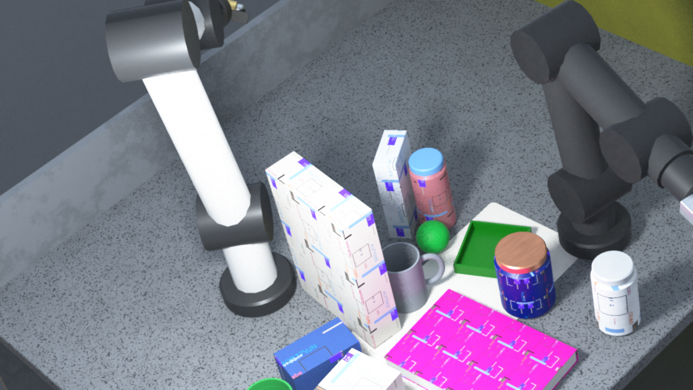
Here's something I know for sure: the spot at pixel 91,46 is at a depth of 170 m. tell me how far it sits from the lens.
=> It looks closer to 4.2 m, so I'd double-check that 170 m.
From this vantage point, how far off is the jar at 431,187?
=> ~2.4 m
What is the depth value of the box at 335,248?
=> ~2.2 m
